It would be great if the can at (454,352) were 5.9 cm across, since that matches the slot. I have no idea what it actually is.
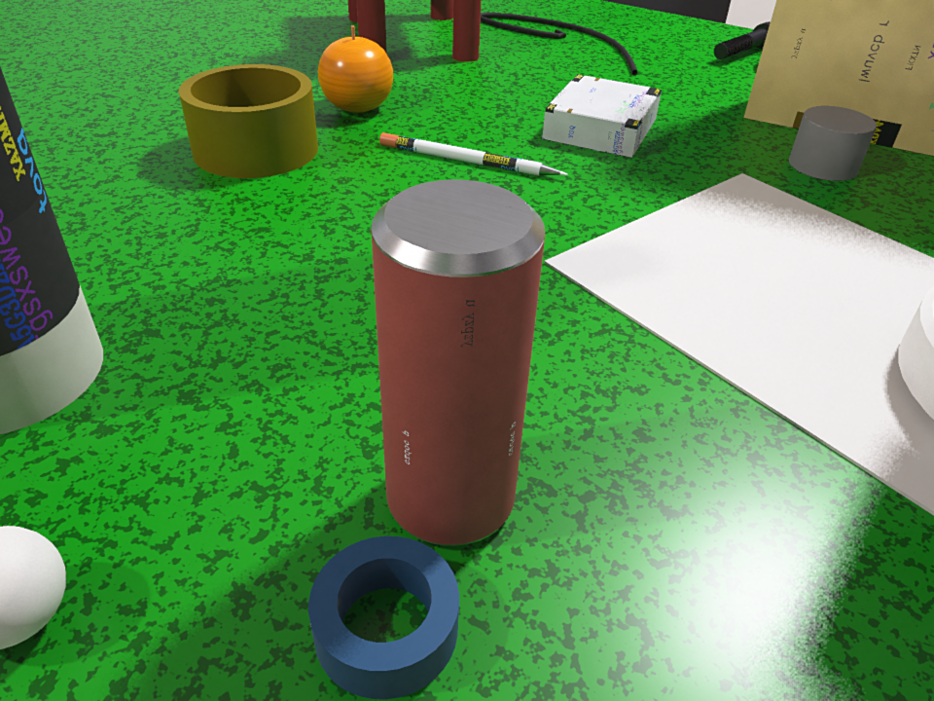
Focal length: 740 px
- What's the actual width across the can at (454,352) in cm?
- ~5 centimeters.
